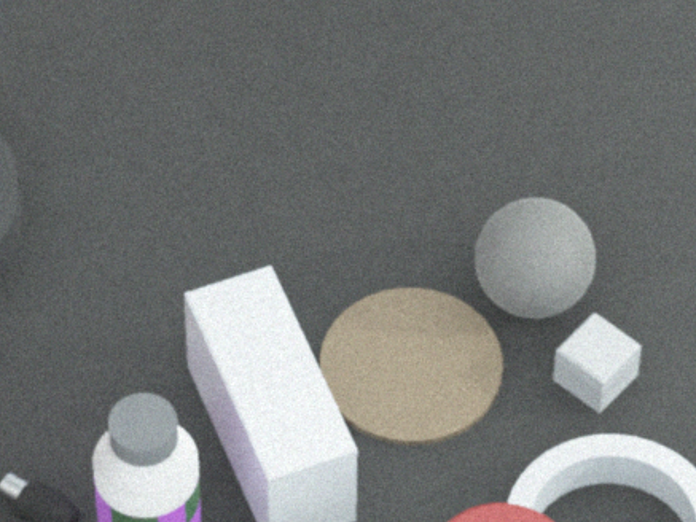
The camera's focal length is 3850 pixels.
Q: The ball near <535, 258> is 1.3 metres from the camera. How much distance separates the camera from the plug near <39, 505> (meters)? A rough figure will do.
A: 1.3 metres
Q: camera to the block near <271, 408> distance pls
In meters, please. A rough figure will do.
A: 1.3 metres
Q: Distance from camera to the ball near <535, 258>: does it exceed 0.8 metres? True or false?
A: True
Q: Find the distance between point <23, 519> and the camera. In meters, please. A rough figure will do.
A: 1.3 metres
